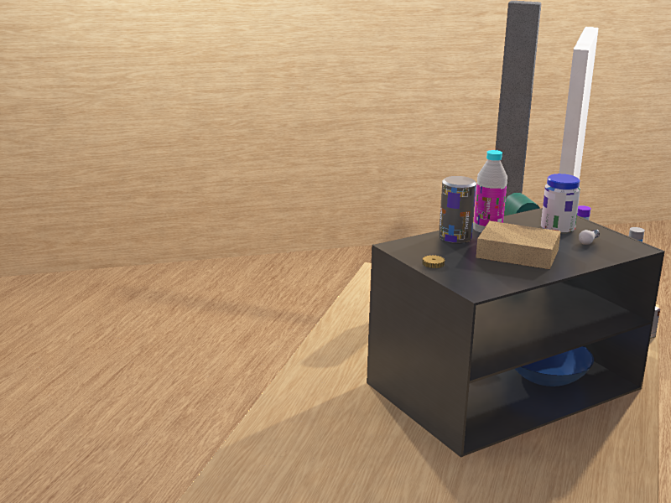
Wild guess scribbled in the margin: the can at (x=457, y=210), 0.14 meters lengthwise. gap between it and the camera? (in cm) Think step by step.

Physical span ~ 13.3 cm
Edge pixels: (454, 243), (459, 176)
Span in the image = sqrt((459 - 454)**2 + (243 - 176)**2) = 67 px
Focal length ~ 920 px
Depth = focal length * physical span / span in the image = 920 * 13.3 / 67 = 182.6 cm
